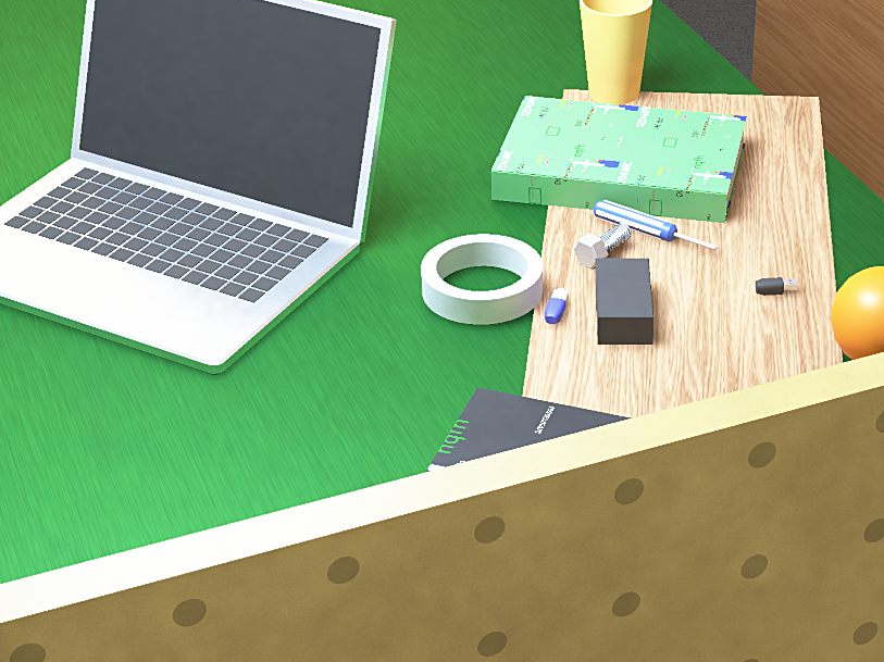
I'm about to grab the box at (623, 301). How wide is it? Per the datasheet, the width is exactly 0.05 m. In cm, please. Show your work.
Real size = 5.0 cm (from the question)
Answer: 5.0 cm
